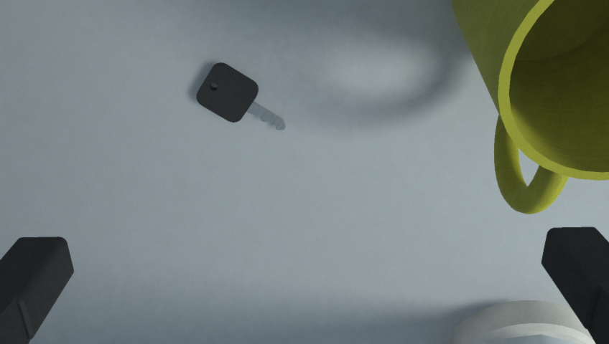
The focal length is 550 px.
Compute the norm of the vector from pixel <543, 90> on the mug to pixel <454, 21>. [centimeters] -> About 4.8cm
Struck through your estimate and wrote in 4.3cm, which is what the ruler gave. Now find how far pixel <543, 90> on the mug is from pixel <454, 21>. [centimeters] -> 4.3cm
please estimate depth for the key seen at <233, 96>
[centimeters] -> About 23cm
